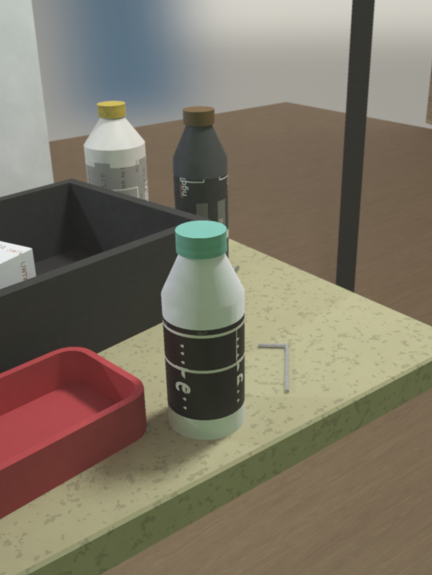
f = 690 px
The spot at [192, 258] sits 15.4 inches from the camera.
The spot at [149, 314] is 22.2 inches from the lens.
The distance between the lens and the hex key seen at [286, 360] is 20.1 inches.
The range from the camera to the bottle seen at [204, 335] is 15.8 inches.
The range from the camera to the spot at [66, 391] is 18.9 inches.
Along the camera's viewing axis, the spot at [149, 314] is 22.2 inches out.
